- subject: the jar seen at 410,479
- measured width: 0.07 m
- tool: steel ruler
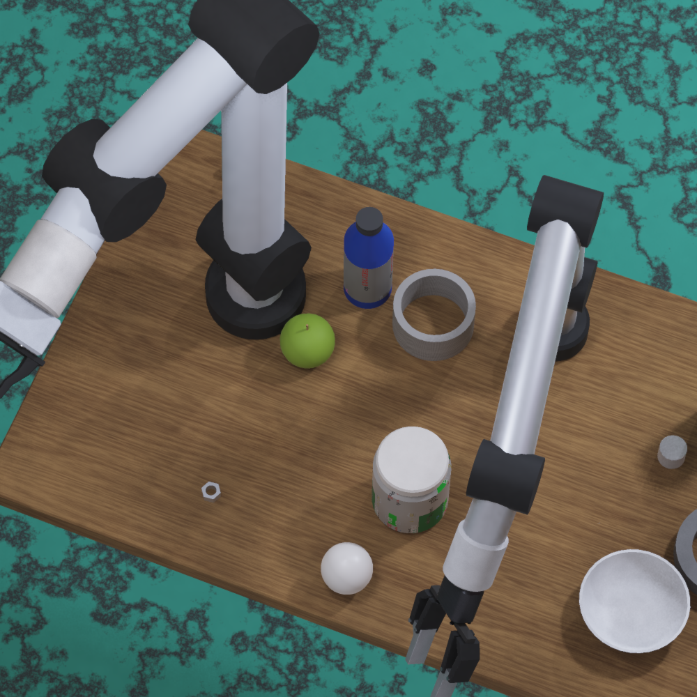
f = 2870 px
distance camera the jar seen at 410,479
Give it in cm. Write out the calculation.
Actual size = 7.0 cm (given)
Edges: (372, 477), (450, 482)
Apparent size = sqrt((450 - 372)^2 + (482 - 477)^2) = 78 px
Depth = focal length * actual size / apparent size = 2870 * 7.0 / 78 = 257.6 cm
